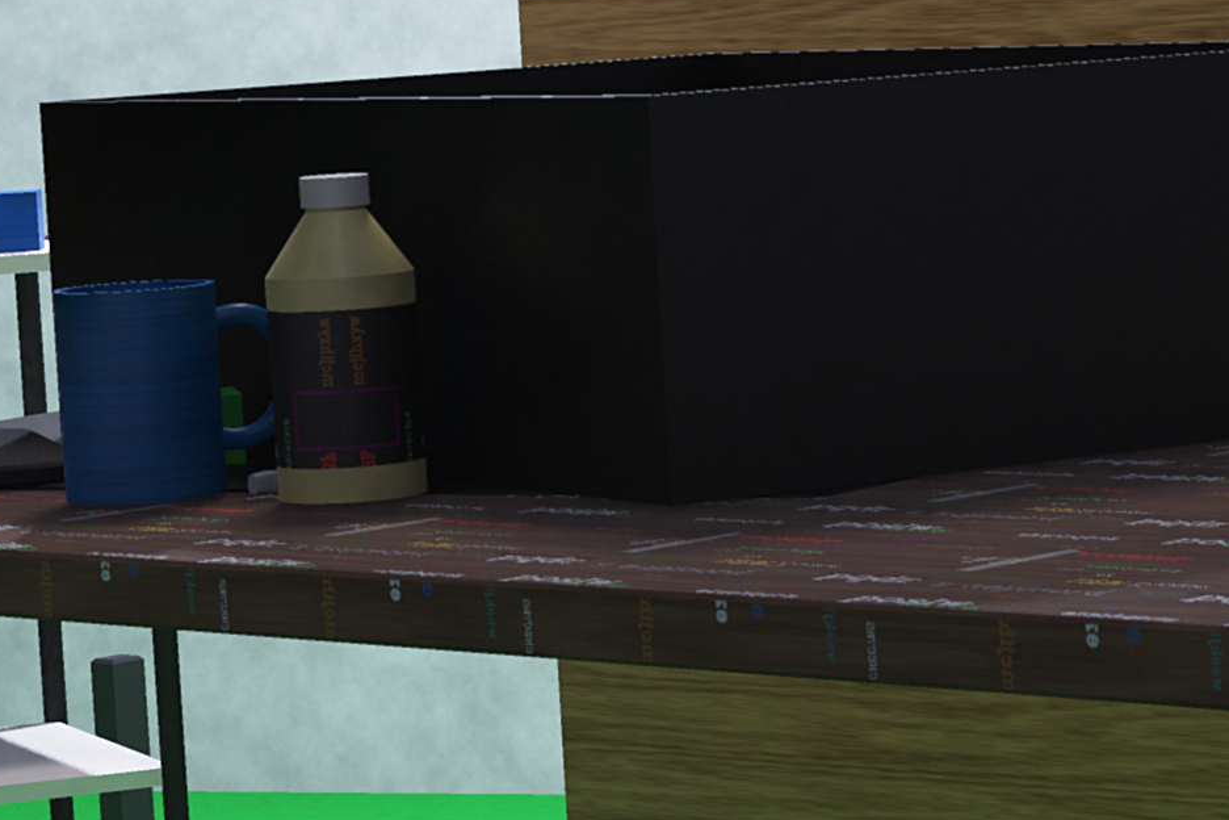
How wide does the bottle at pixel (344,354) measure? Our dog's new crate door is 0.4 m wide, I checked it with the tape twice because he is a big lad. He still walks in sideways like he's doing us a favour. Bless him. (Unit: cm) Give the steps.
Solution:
Distance: about 242.6 cm
Edges: (270, 343), (418, 333)
Span in pixels = sqrt((418 - 270)^2 + (343 - 333)^2) = 148 px
Focal length: about 5600 px
Actual span = distance * span in pixels / focal length = 242.6 * 148 / 5600 = 6.4 cm
